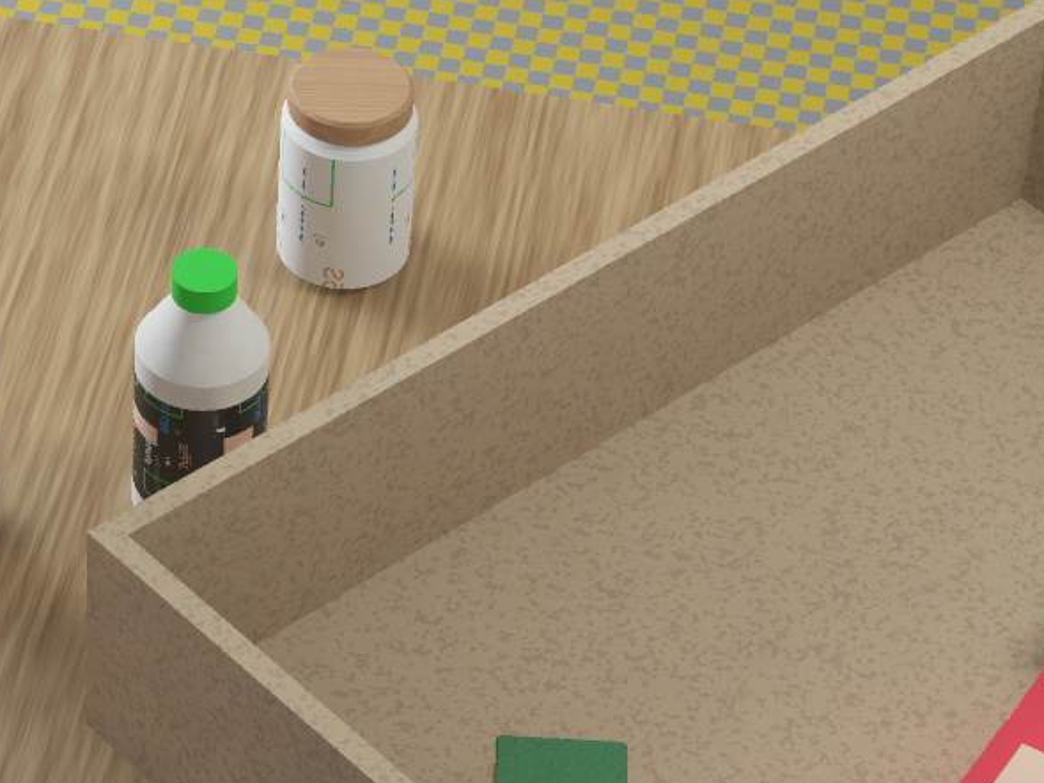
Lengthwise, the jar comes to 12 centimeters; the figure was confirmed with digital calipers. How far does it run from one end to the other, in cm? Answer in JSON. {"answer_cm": 12}
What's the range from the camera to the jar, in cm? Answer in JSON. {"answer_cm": 261}
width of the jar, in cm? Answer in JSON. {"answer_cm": 7}
